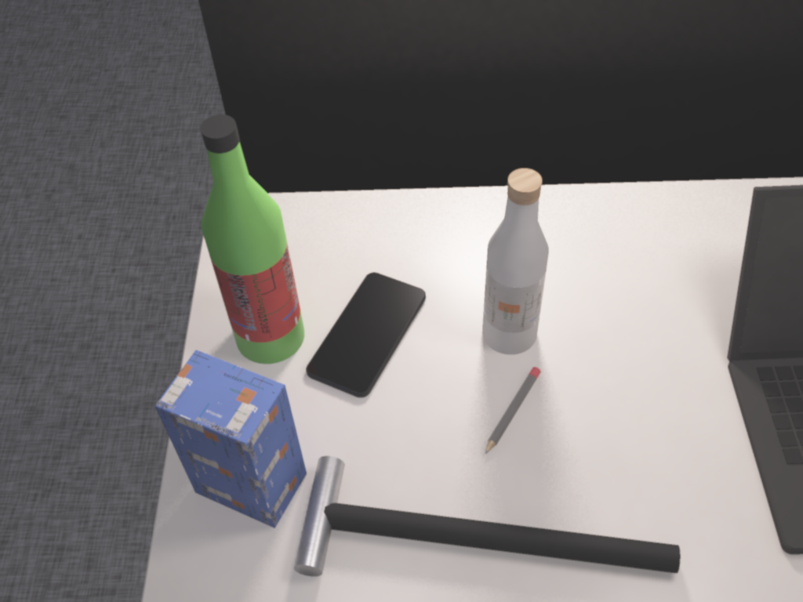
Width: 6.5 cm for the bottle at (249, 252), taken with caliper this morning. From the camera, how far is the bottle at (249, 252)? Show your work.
Real span = 6.5 cm (as stated)
Endpoints: (207, 247), (284, 231)
Span in the image = sqrt((284 - 207)^2 + (247 - 231)^2) = 79 px
Focal length: about 910 px
Distance from the camera = focal length * real span / span in the image = 910 * 6.5 / 79 = 74.9 cm
